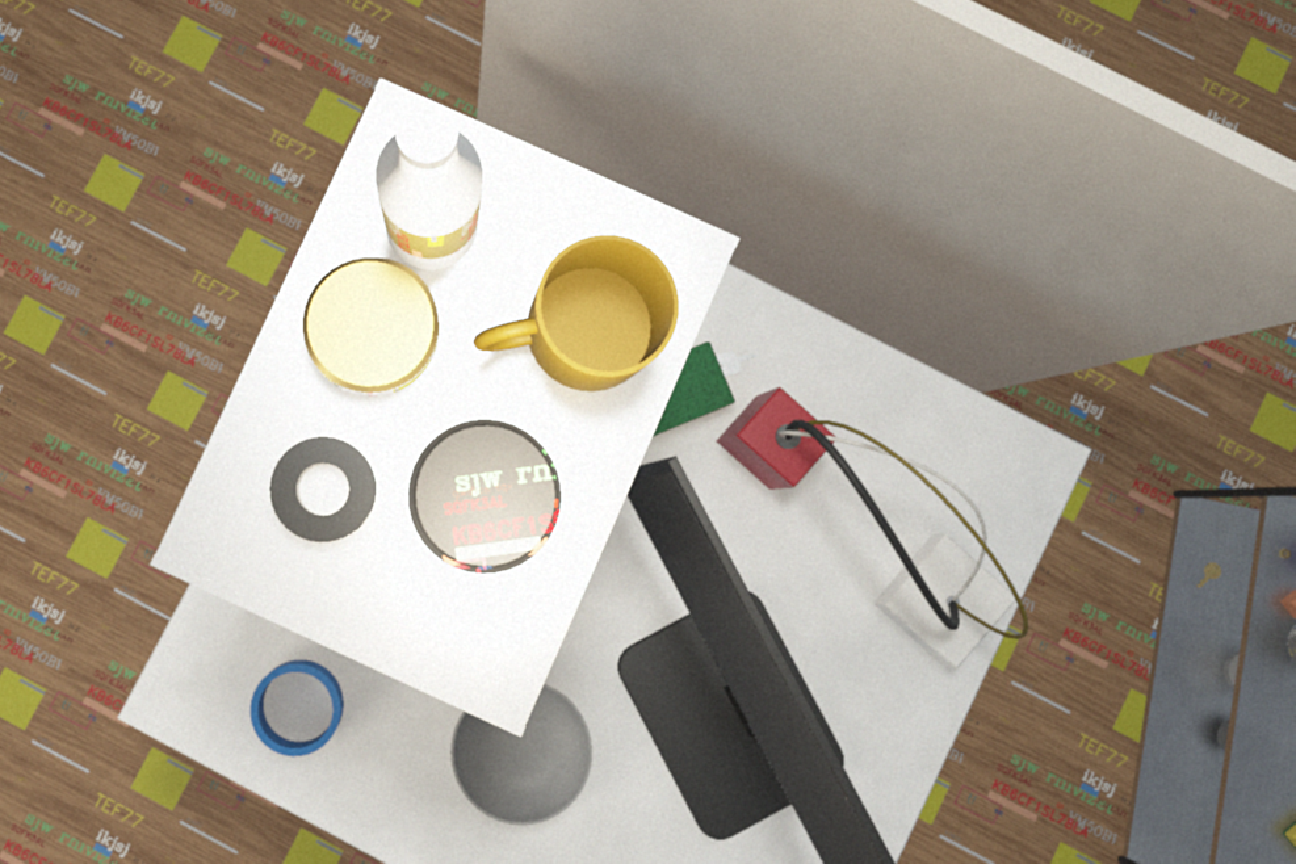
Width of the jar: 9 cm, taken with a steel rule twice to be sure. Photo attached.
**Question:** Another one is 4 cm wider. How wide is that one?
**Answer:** 13 cm.

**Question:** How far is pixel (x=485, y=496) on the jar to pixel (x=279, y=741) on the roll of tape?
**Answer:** 82 cm.

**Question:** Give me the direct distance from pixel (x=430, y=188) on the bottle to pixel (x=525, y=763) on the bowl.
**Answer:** 98 cm.

